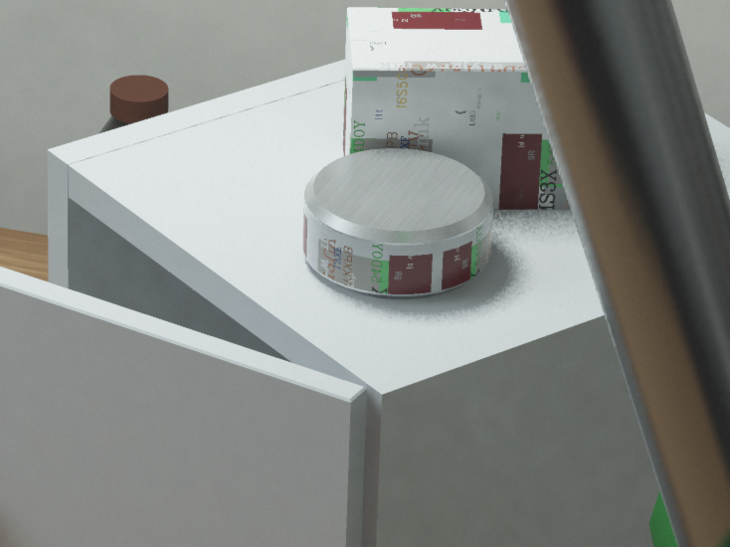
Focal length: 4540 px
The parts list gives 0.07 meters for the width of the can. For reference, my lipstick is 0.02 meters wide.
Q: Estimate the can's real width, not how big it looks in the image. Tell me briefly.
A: The can measures 0.07 meters across.
